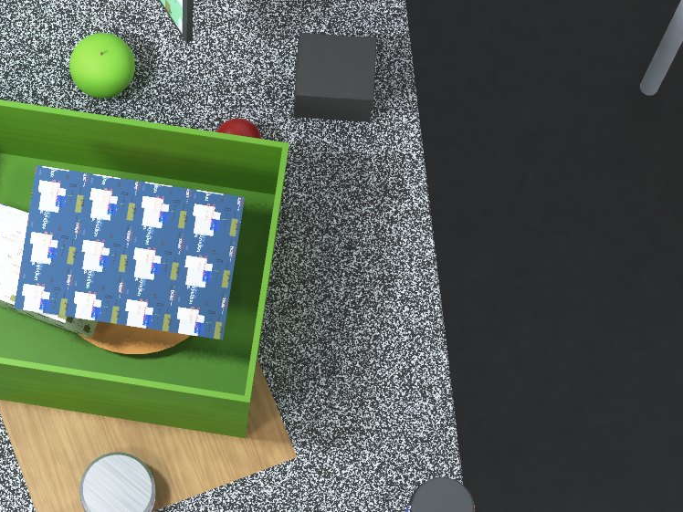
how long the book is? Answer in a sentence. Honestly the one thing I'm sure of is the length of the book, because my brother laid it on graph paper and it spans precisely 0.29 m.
The true length of the book, not its pixel size, is 0.29 m.

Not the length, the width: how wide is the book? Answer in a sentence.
The physical width of the book comes out to 0.2 m.

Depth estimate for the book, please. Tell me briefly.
The depth at the book is 3.5 m.

